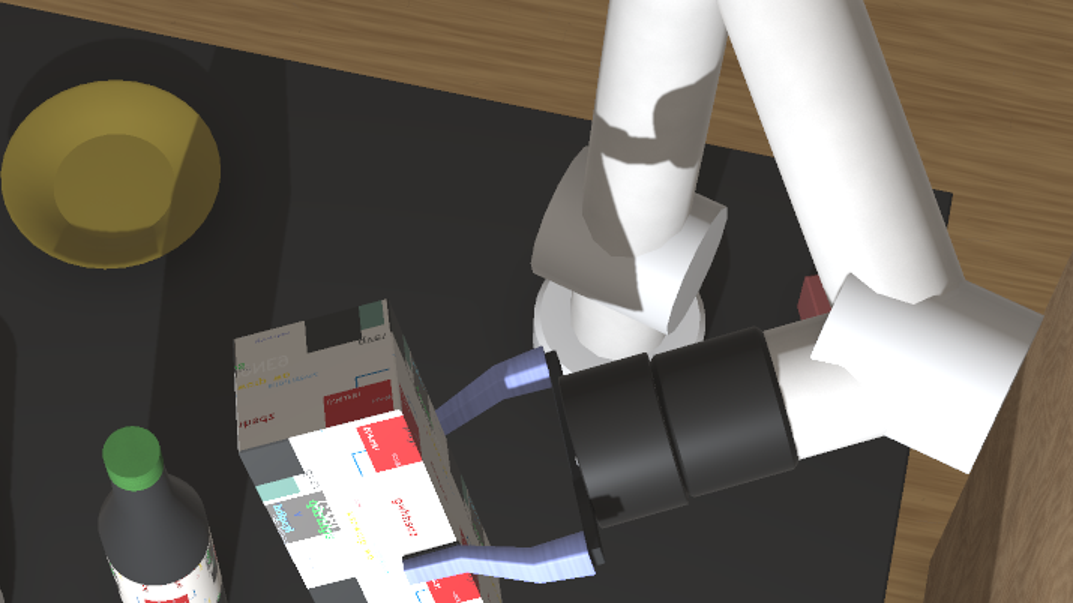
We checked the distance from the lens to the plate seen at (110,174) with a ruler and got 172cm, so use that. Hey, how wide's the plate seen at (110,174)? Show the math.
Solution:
Depth ≈ 172.0 cm (as stated)
Edge pixels: (2, 174), (219, 174)
Size in the image = 219 - 2 = 217 px
Focal length ≈ 2480 px
True size = depth · size in the image / focal length = 172.0 · 217 / 2480 = 15.1 cm
